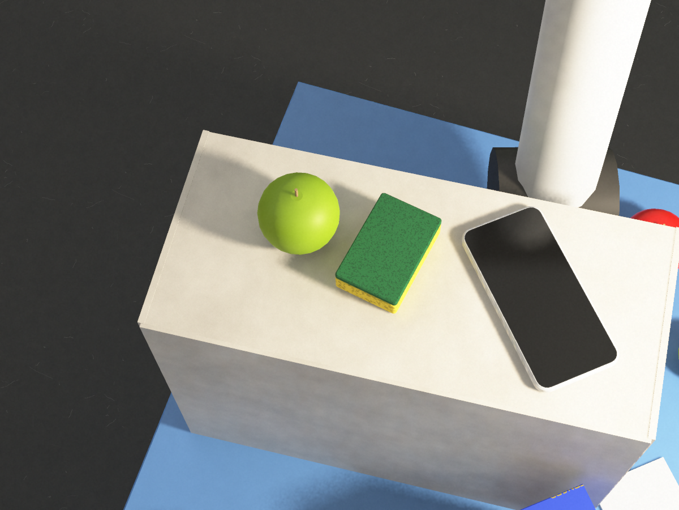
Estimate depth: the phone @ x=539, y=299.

93.4 centimeters

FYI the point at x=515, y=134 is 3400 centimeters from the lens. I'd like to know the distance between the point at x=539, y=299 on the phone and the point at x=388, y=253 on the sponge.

13.1 centimeters

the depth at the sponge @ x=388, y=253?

93.6 centimeters

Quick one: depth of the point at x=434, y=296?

94.6 centimeters

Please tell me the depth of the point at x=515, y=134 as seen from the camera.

It looks closer to 221.2 centimeters, so I'd double-check that 3400 centimeters.

